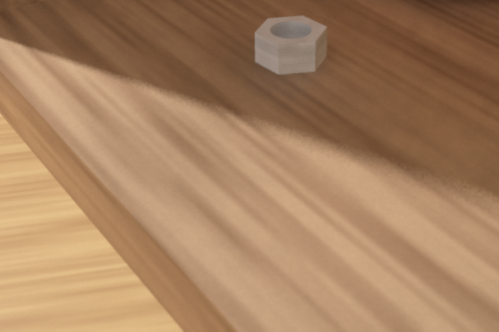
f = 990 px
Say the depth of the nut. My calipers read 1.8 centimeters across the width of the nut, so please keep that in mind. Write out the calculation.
Physical span = 1.8 cm (your figure)
Edge pixels: (255, 45), (326, 45)
Span in pixels = 326 − 255 = 71 px
Depth = focal length × physical span / span in pixels = 990 × 1.8 / 71 = 25.1 cm
